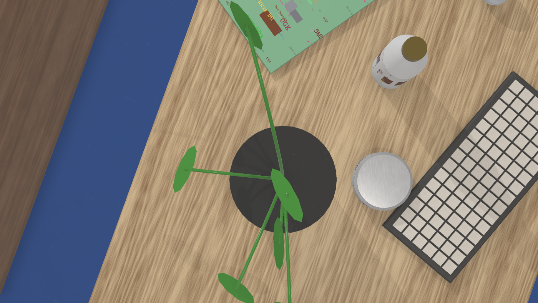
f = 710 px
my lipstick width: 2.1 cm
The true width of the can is 9 cm.
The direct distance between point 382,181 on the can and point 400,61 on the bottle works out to 19 cm.
